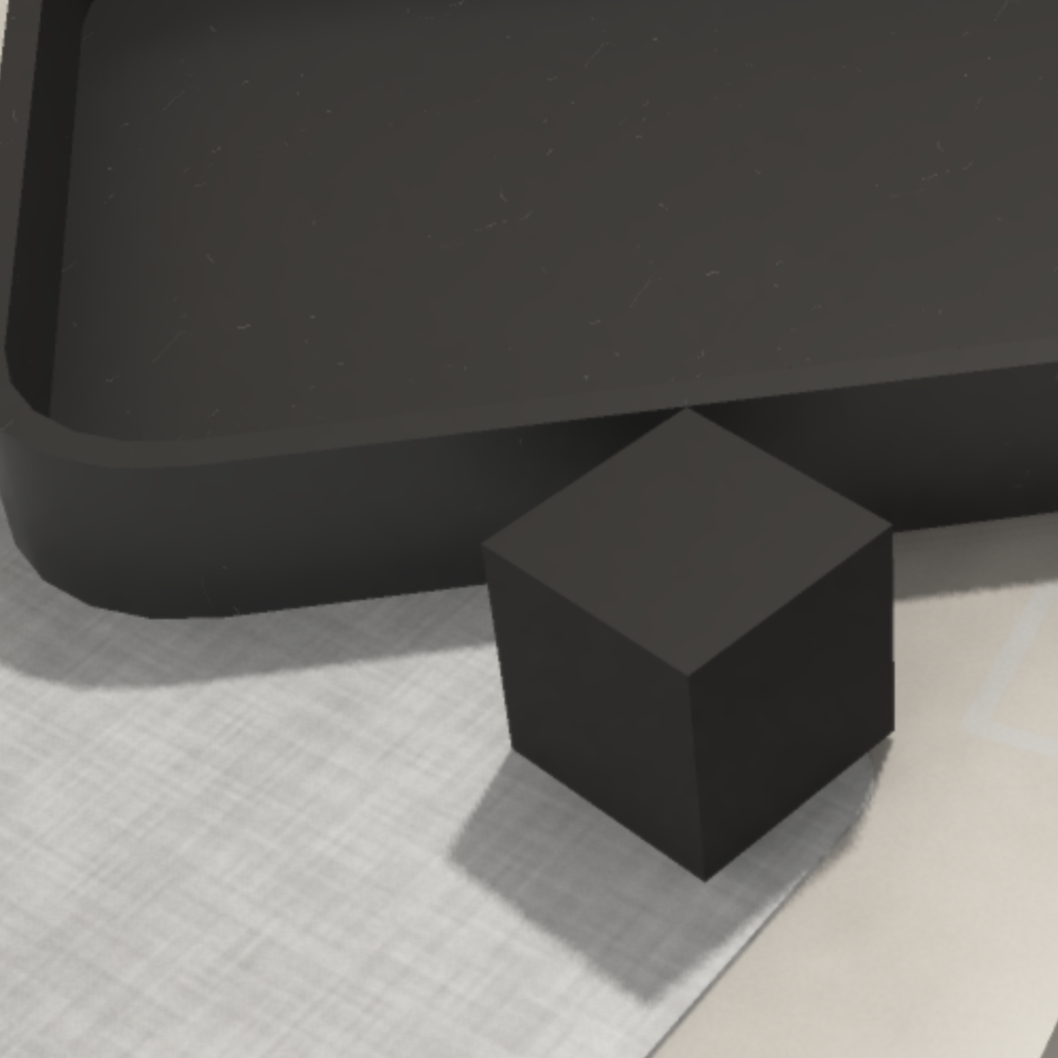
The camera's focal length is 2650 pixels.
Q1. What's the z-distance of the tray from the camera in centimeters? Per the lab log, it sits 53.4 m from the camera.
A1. I think there's been a mix-up: it looks like 53.4 centimetres, not 53.4 m.

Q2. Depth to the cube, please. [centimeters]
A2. Its depth is about 37.4 centimetres.

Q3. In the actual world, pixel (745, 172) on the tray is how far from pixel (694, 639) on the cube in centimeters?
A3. Just about 18.5 centimetres.

